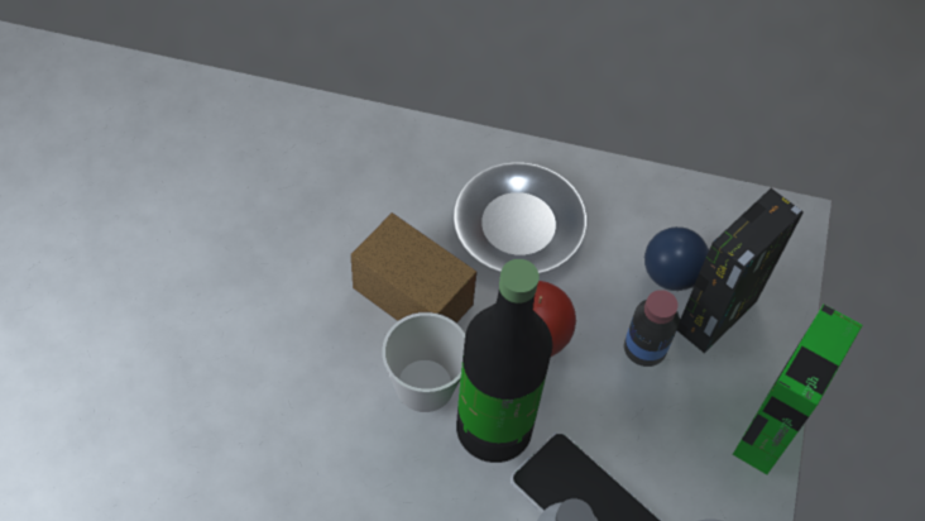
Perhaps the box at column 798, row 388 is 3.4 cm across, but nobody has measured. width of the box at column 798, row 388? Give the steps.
Depth ≈ 105.6 cm
Edge pixels: (777, 377), (818, 402)
Size in pixels = √((818 - 777)² + (402 - 377)²) = 48 px
Focal length ≈ 1230 px
True size = depth × size in pixels / focal length = 105.6 × 48 / 1230 = 4.1 cm
